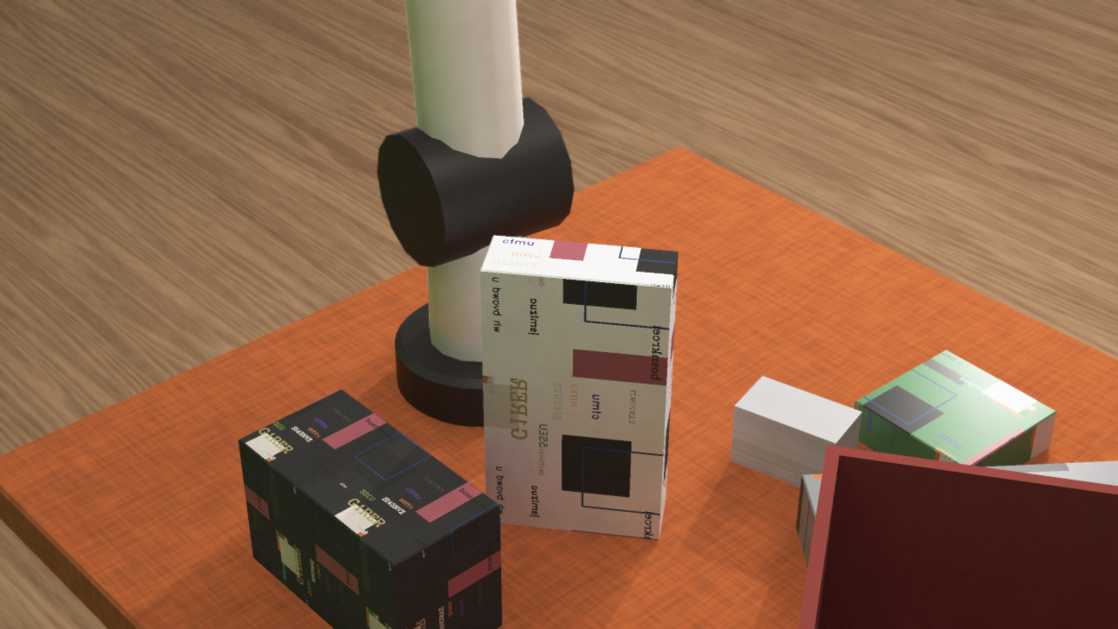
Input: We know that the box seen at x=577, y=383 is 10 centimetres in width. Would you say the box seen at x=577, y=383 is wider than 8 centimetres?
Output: yes
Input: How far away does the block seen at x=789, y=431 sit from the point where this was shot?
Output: 97 centimetres
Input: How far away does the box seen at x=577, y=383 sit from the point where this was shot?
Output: 90 centimetres
